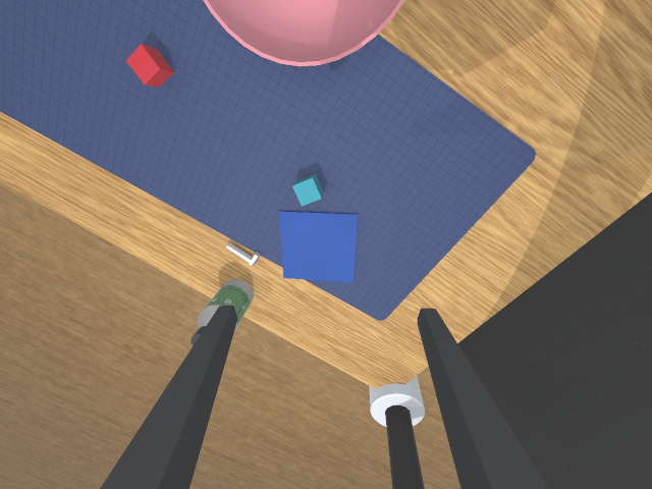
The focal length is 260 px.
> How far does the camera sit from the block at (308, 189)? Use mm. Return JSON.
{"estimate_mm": 293}
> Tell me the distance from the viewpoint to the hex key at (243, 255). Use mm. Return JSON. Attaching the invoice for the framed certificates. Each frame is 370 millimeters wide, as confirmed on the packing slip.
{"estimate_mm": 358}
